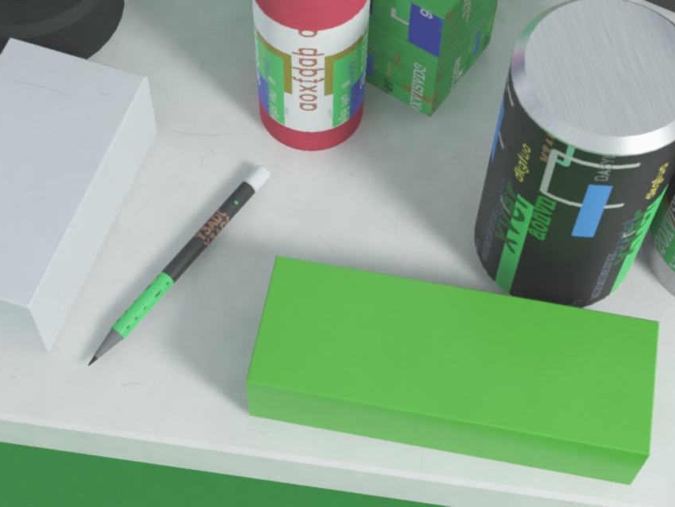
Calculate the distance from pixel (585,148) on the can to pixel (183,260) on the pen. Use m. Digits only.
0.181
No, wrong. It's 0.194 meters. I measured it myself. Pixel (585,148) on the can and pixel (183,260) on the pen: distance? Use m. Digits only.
0.194
